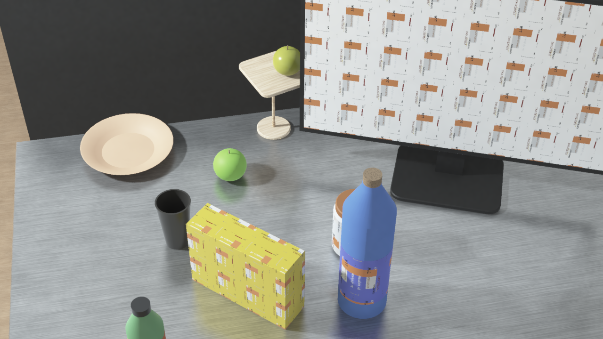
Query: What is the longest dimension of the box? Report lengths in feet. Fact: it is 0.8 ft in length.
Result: 0.8 ft
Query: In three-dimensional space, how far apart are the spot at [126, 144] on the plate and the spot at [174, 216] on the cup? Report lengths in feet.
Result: 1.2 ft
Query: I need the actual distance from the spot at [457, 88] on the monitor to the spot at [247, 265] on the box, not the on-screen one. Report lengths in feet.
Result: 1.8 ft
